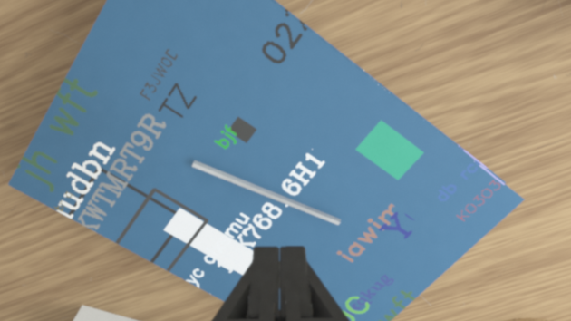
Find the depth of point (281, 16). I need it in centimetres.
roughly 15.6 cm
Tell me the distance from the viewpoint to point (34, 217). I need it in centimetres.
roughly 21 cm
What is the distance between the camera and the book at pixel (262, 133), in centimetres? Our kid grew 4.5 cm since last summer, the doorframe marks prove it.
roughly 17.5 cm
